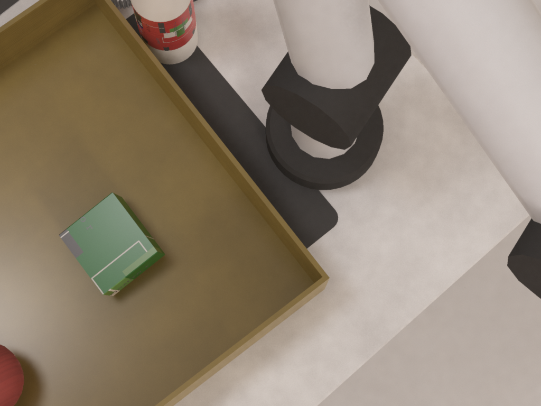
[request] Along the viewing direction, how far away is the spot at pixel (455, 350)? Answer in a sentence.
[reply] I'd say 172.5cm.
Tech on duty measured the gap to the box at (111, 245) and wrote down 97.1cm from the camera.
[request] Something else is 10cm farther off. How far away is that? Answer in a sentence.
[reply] That comes to 107.1cm.
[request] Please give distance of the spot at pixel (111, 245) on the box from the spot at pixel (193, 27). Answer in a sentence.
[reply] I get 22.4cm.
